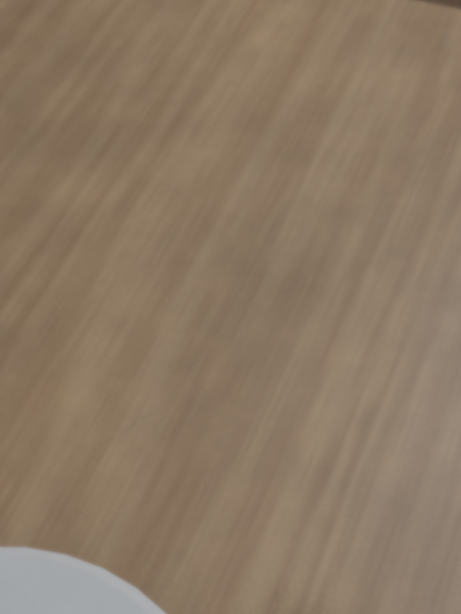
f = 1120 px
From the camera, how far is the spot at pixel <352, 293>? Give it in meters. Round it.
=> roughly 0.46 m
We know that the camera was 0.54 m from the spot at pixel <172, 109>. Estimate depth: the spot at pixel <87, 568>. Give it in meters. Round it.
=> roughly 0.37 m
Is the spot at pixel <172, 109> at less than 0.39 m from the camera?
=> no
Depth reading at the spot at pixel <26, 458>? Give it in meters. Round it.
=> roughly 0.42 m
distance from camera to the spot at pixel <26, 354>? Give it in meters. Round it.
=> roughly 0.45 m
